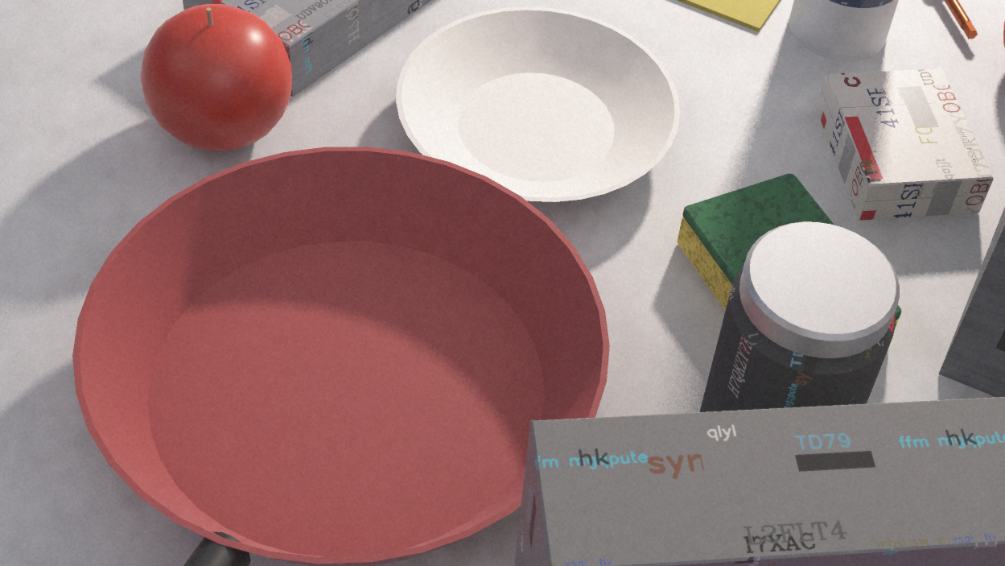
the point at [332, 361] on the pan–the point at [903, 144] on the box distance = 33 centimeters.
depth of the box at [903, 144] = 82.9 centimeters.
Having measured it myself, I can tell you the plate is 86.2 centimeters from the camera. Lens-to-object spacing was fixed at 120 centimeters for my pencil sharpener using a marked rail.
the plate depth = 86.2 centimeters.
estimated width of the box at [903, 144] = 7.7 centimeters.
